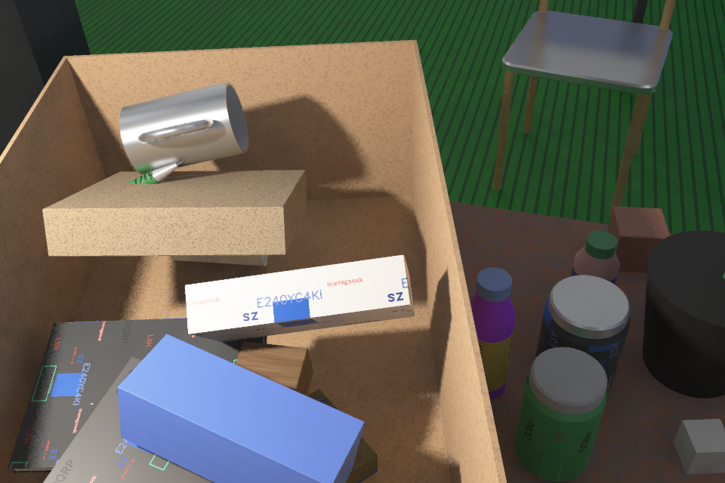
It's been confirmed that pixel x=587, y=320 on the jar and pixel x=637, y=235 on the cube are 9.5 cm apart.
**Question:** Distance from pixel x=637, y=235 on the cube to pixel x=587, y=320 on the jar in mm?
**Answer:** 95 mm.

